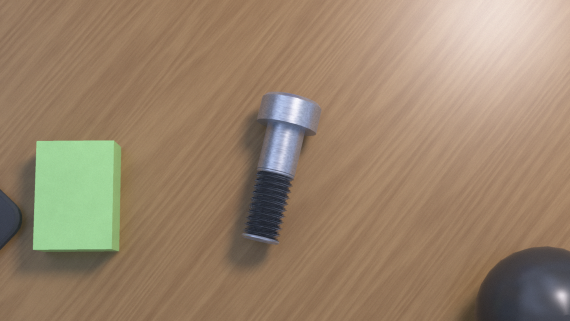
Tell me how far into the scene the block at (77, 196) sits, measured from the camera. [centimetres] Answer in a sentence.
I'd estimate 45.6 centimeters.

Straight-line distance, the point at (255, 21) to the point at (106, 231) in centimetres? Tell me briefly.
Close to 13.7 centimeters.

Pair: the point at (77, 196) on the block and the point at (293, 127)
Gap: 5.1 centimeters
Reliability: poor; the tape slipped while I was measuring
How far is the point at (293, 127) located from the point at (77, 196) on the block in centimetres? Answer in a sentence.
I get 11.3 centimeters.

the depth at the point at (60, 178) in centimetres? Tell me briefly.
Somewhere near 45.8 centimeters.

